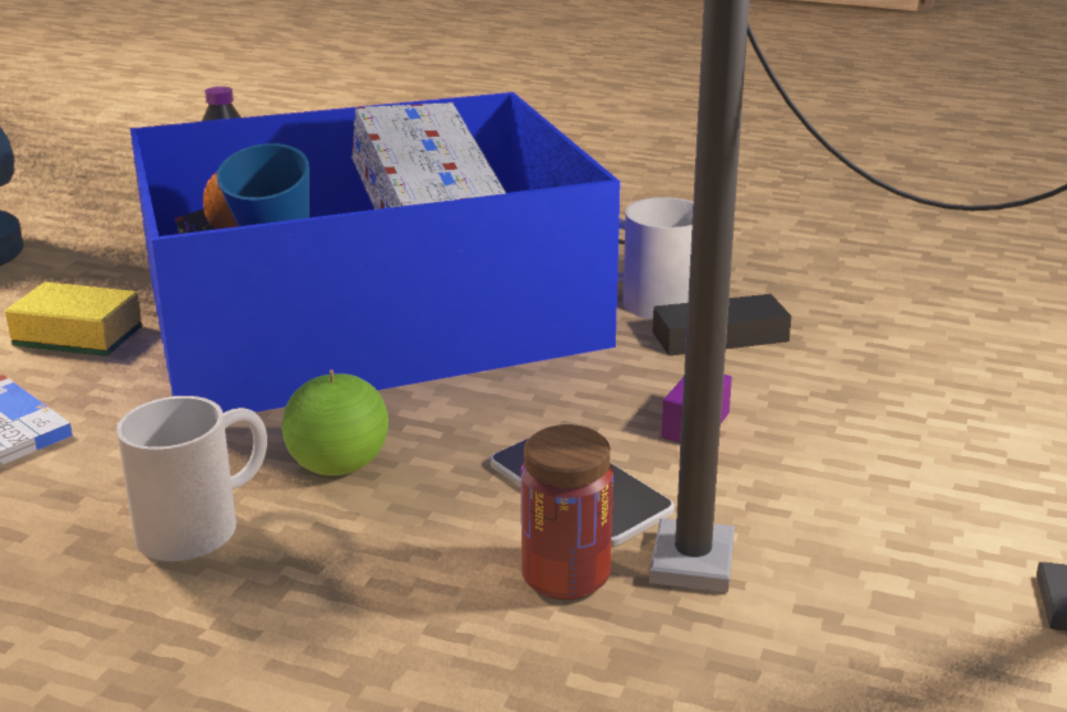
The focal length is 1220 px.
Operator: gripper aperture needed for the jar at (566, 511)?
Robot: approx. 60 mm
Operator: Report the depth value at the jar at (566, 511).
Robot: approx. 803 mm
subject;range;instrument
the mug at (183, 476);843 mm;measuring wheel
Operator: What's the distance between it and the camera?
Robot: 843 mm
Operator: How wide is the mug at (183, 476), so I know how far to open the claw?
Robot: approx. 104 mm
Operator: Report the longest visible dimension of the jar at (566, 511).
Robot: approx. 117 mm
